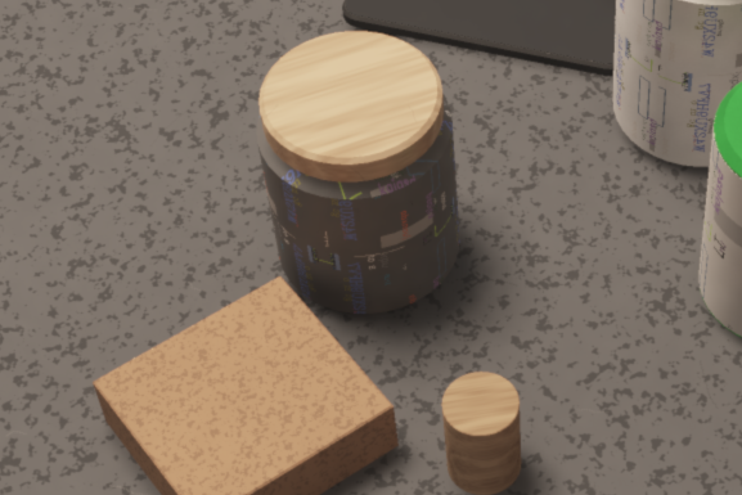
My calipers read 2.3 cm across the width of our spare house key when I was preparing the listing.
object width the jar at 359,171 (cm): 8.1
